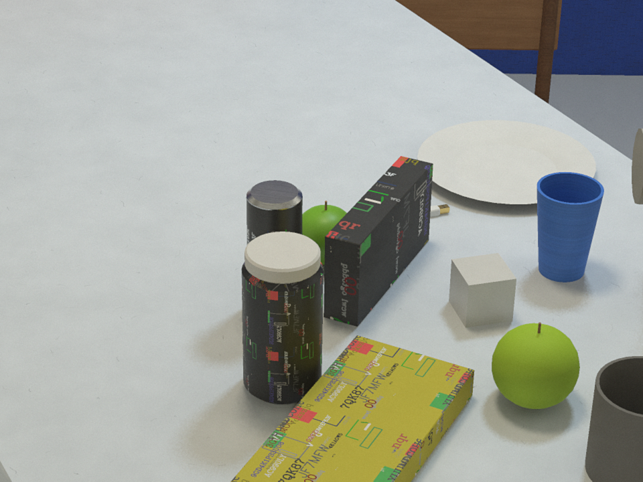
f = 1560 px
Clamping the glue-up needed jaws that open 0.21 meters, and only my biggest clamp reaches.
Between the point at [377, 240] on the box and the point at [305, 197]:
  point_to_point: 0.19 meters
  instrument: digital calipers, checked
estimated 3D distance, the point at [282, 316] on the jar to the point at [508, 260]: 0.28 meters
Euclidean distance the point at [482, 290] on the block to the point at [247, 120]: 0.4 meters
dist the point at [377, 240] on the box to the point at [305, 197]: 0.19 meters
